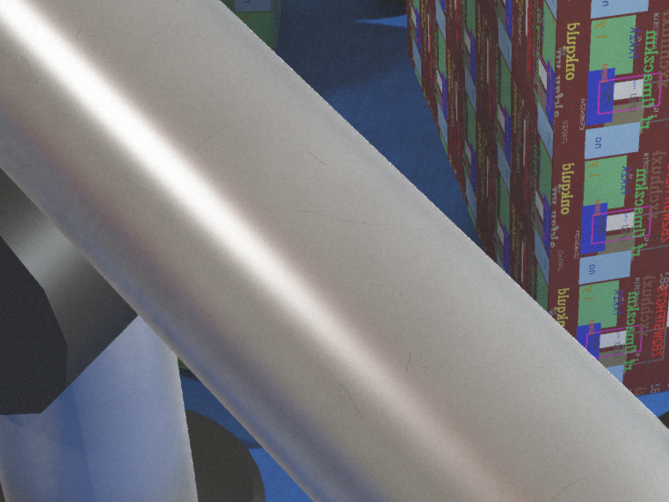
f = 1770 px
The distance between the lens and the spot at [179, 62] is 16 inches.
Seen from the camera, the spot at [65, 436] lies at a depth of 22.9 inches.
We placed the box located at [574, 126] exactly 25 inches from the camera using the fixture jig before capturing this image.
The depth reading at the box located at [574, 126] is 25 inches.
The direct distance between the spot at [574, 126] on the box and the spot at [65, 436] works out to 8.3 inches.
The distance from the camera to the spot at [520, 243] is 28.5 inches.
